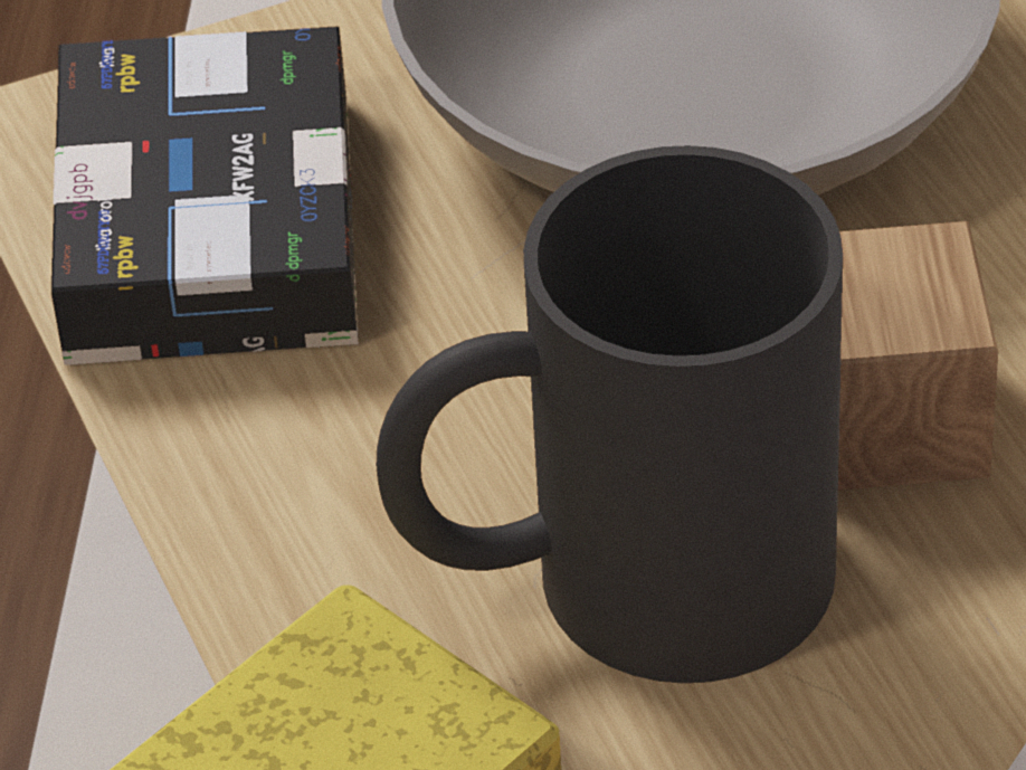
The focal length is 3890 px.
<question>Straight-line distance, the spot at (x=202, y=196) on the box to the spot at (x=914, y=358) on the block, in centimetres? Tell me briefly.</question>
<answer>18.8 centimetres</answer>
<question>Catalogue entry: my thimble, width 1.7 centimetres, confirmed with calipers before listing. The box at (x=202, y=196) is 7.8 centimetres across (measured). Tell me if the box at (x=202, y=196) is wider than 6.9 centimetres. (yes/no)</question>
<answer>yes</answer>
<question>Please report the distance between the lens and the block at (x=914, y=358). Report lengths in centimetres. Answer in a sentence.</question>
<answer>That's 95.8 centimetres.</answer>
